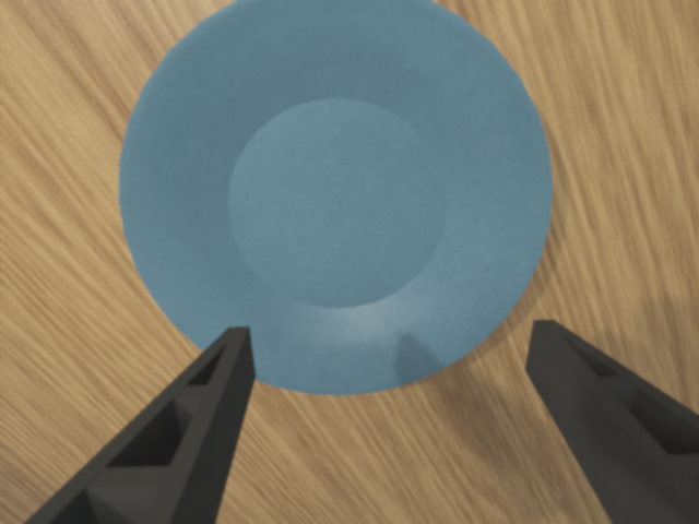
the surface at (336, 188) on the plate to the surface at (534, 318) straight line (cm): 11.1
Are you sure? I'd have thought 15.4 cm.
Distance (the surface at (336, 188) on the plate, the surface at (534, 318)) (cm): 11.1
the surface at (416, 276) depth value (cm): 18.7
